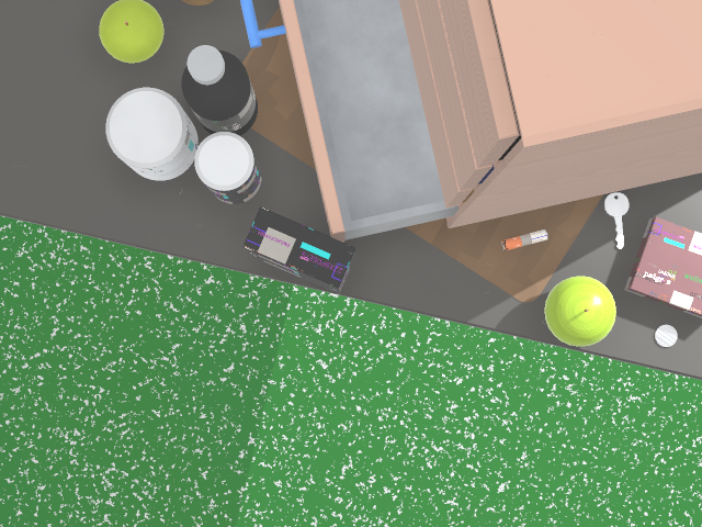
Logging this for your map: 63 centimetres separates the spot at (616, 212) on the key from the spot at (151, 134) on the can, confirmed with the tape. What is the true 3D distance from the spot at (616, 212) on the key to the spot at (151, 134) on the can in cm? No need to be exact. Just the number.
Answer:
63
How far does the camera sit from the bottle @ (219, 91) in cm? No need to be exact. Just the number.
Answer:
172
